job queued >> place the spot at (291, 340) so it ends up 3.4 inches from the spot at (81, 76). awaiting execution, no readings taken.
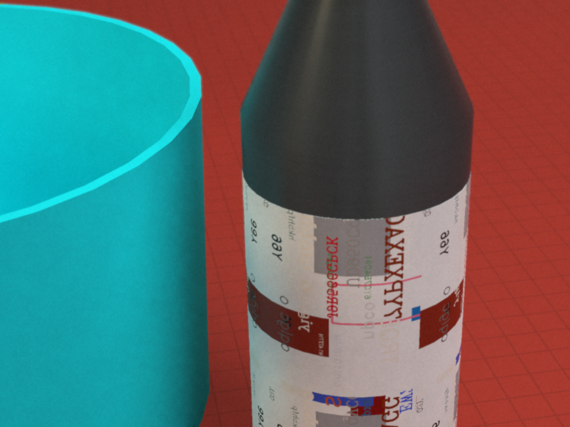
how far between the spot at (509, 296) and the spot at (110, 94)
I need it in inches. 5.9 inches
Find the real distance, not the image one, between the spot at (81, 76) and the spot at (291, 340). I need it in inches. 5.8 inches
